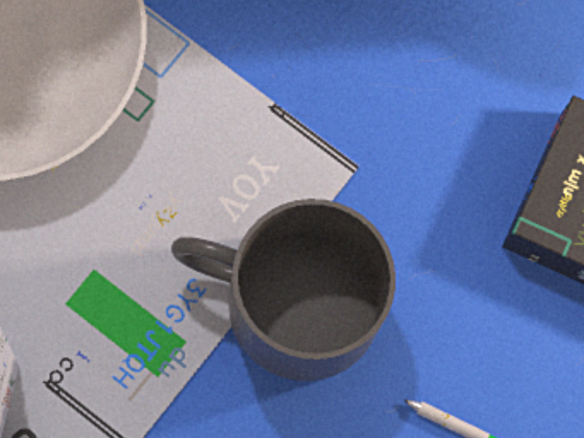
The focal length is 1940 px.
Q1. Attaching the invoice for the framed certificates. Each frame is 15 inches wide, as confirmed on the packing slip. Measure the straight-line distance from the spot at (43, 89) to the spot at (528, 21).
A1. 11.5 inches.

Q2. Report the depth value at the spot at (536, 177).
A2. 43.5 inches.

